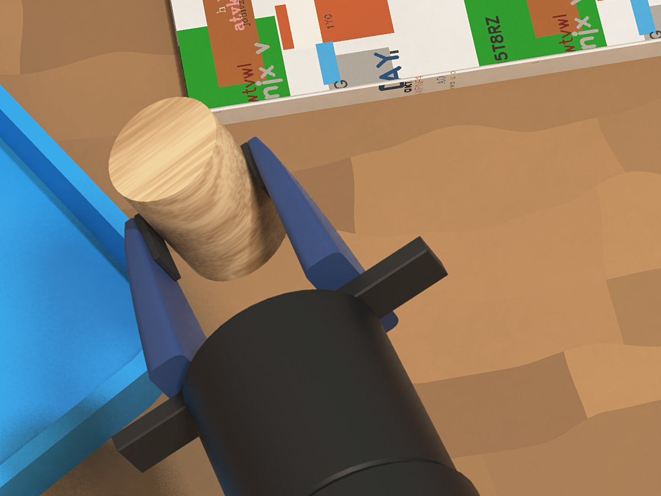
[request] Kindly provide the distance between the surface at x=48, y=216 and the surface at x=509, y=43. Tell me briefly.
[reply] Roughly 19.5 cm.
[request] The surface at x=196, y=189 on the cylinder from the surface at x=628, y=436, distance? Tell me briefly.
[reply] About 32.1 cm.
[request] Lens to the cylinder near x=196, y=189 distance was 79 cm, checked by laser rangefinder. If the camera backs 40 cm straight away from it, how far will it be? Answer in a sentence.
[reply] That would be 119 cm.
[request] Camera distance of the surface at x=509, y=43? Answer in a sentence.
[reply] The camera is 111.8 cm from the surface at x=509, y=43.
